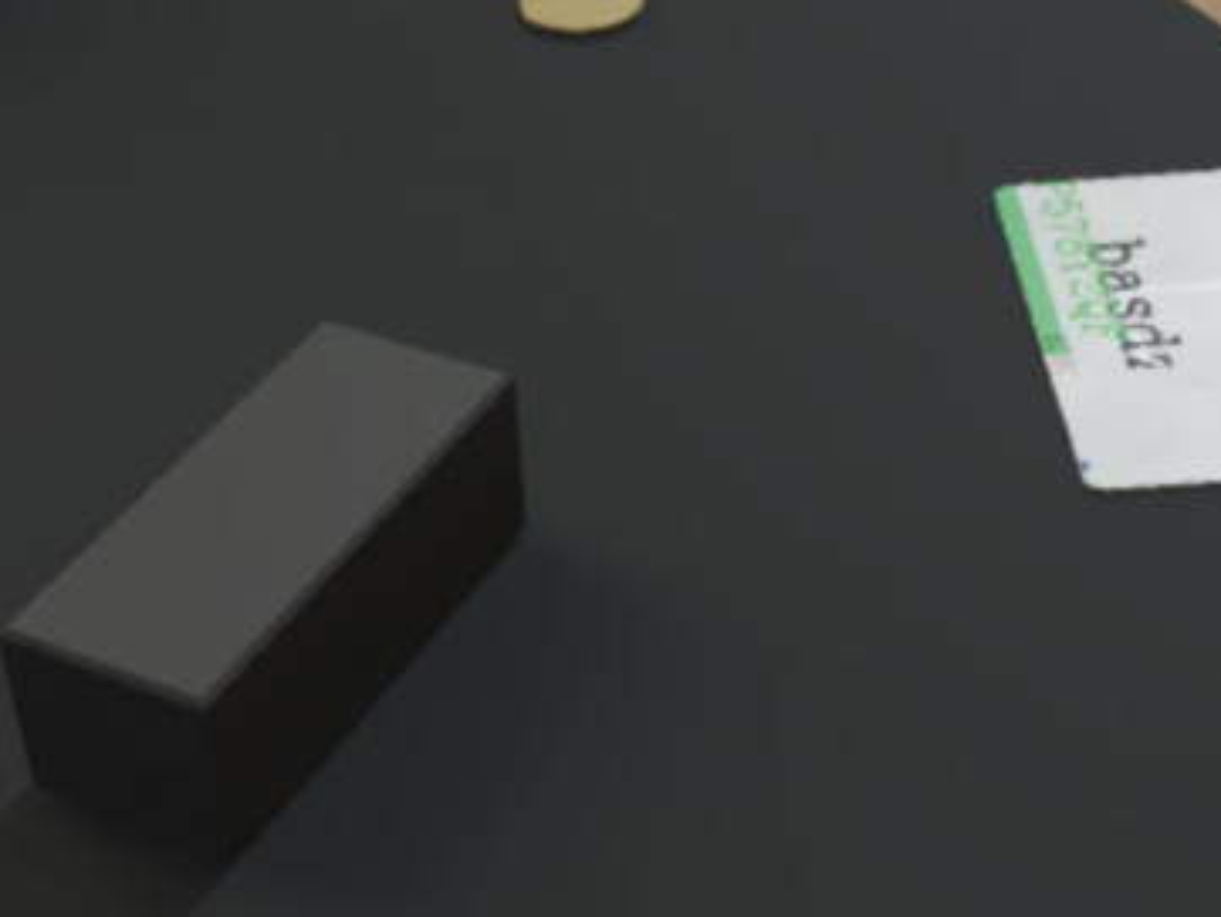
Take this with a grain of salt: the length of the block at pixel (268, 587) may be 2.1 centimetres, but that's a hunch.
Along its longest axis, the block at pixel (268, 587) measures 8.5 centimetres.
